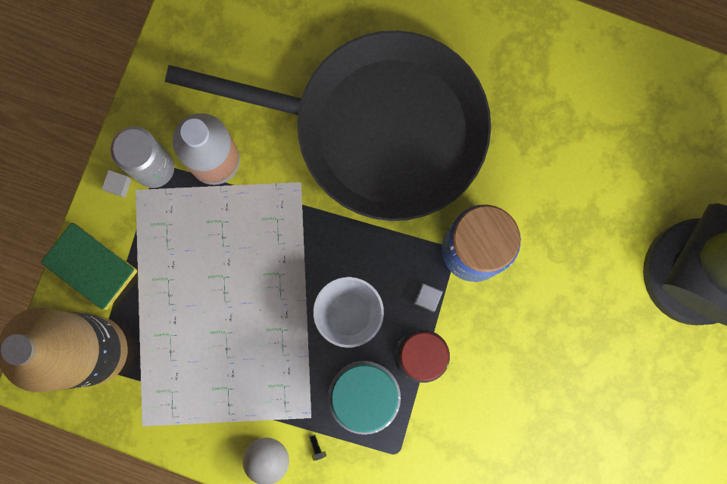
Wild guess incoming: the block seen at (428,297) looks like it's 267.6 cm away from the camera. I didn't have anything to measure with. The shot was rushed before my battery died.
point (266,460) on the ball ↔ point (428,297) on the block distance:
27.9 cm
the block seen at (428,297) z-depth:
136.6 cm
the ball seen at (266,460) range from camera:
131.6 cm
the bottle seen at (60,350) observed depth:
112.6 cm
